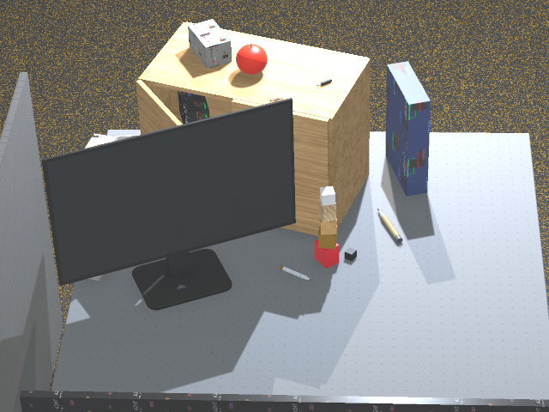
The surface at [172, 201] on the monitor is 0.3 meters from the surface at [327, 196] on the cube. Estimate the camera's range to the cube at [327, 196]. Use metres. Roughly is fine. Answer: 3.3 meters.
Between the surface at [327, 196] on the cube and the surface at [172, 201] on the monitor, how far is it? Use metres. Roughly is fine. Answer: 0.3 meters.
